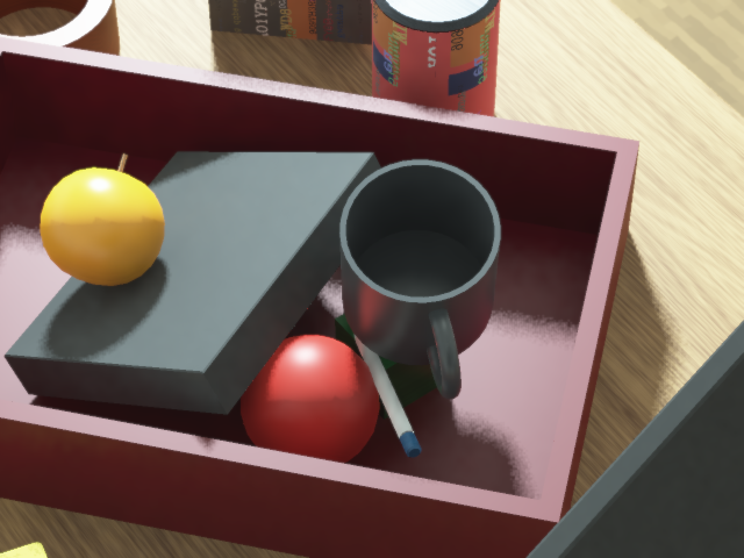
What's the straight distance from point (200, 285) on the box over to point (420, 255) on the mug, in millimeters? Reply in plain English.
It's about 119 mm.
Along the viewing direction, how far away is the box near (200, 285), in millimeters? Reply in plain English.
About 1210 mm from the camera.
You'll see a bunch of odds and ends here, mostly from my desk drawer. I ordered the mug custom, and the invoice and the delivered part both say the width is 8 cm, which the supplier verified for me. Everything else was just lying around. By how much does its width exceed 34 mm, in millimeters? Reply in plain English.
That would be 46 mm.
